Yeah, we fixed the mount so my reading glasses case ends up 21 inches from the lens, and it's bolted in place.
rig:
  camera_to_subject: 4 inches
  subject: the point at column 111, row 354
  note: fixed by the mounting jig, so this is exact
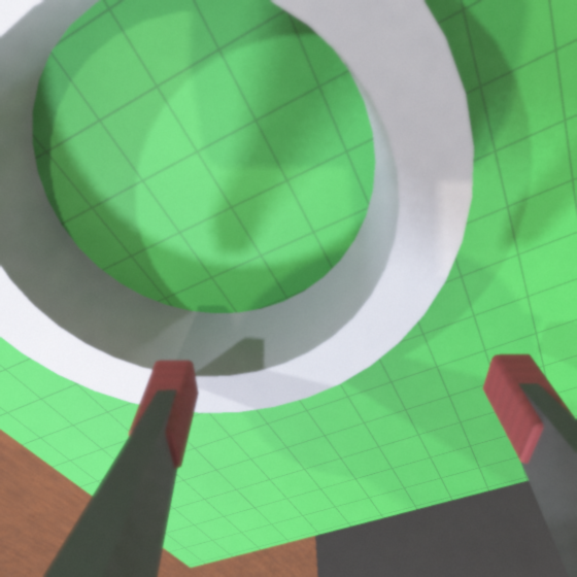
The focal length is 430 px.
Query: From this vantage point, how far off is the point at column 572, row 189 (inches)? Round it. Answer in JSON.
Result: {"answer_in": 4}
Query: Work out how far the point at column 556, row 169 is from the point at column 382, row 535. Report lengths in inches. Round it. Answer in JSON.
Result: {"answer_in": 14}
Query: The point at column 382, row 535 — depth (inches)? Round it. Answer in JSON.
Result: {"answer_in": 15}
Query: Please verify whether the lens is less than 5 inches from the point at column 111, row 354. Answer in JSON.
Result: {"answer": true}
